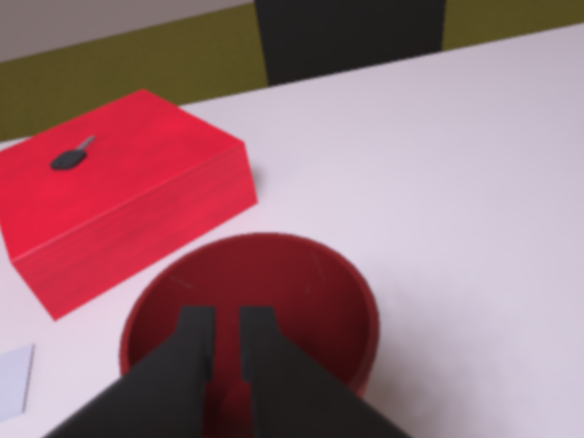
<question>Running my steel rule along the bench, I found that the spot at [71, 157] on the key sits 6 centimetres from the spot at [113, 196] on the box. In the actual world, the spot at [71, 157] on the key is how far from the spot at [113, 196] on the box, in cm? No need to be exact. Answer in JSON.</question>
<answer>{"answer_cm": 6}</answer>
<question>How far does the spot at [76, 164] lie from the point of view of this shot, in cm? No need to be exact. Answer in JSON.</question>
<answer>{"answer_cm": 23}</answer>
